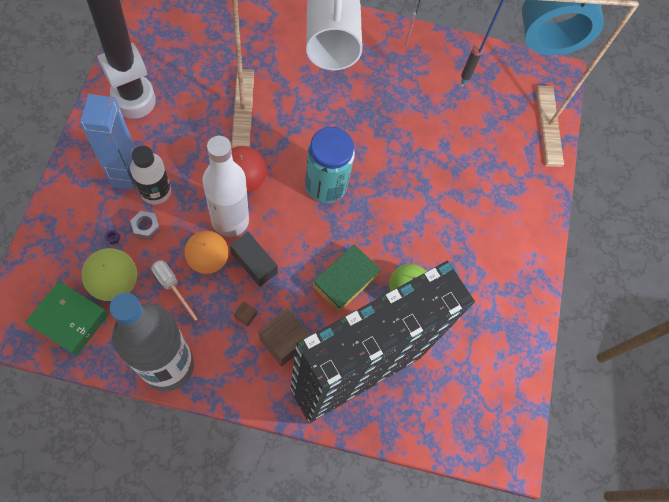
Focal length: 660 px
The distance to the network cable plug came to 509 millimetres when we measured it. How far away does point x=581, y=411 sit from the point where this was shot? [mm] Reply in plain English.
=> Relative to the camera, point x=581, y=411 sits at a depth of 1870 millimetres.
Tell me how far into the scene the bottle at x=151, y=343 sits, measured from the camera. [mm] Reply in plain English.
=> The distance from the camera to the bottle at x=151, y=343 is 760 millimetres.
